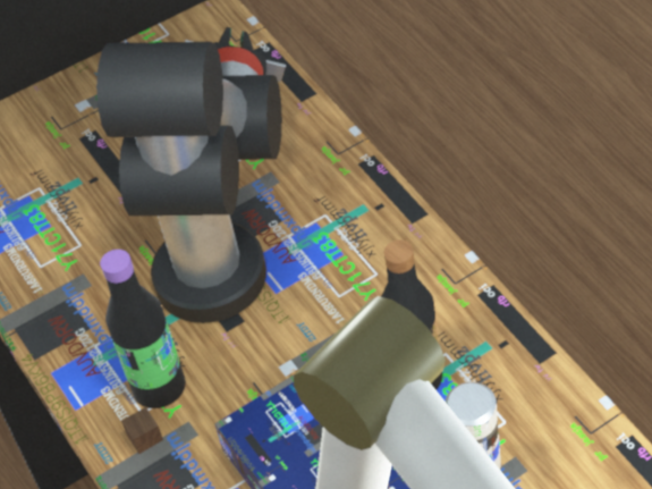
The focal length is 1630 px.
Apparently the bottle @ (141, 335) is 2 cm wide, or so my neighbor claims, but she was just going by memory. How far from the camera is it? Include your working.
Real size ≈ 5.8 cm
Edges: (112, 337), (165, 319)
Size in the image = √((165 - 112)² + (337 - 319)²) = 56 px
Depth = focal length × real size / size in the image = 1630 × 5.8 / 56 = 168.8 cm
